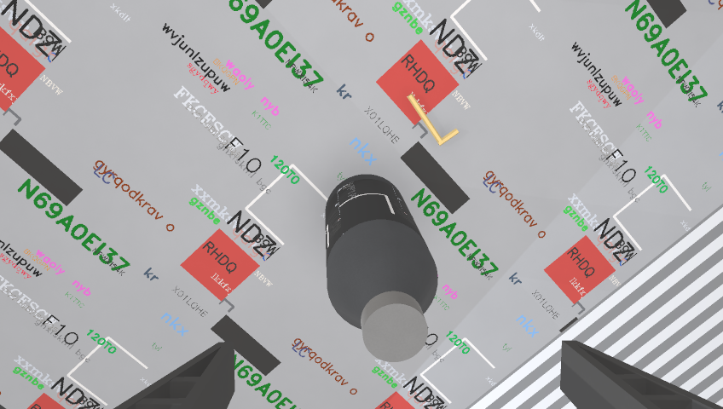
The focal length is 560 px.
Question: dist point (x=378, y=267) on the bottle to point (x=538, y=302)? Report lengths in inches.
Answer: 9.1 inches

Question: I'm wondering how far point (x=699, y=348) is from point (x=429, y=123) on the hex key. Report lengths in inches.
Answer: 49.9 inches

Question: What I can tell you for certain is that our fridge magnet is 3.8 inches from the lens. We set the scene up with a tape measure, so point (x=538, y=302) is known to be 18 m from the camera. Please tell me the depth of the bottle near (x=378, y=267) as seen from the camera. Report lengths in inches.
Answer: 11.1 inches

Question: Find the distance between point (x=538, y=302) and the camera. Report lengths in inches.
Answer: I think there's been a mix-up: it looks like 18.2 inches, not 18 m.

